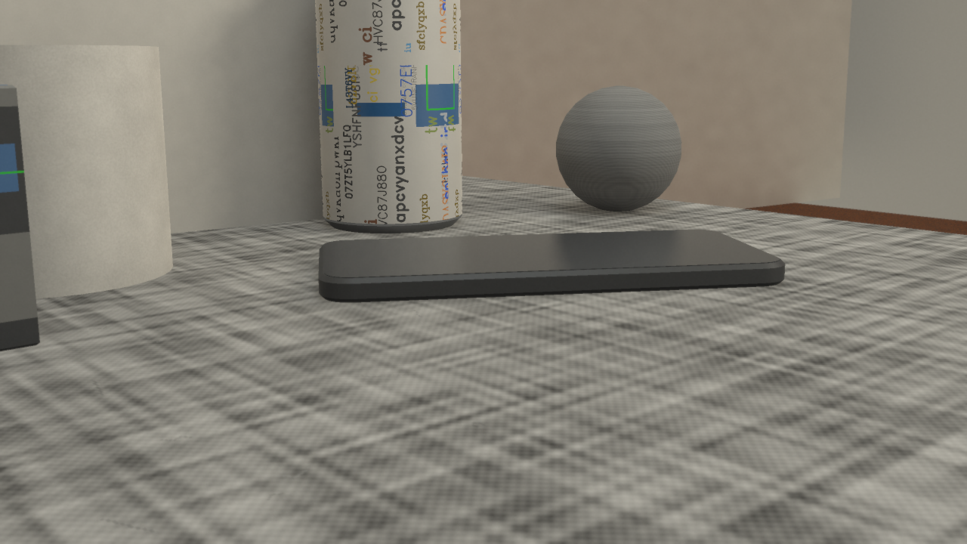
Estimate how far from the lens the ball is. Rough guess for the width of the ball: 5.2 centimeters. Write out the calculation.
True size ≈ 6.1 cm
Endpoints: (556, 148), (681, 148)
Apparent size = 681 - 556 = 125 px
Focal length ≈ 1050 px
Distance from the camera = focal length × true size / apparent size = 1050 × 6.1 / 125 = 51.2 cm
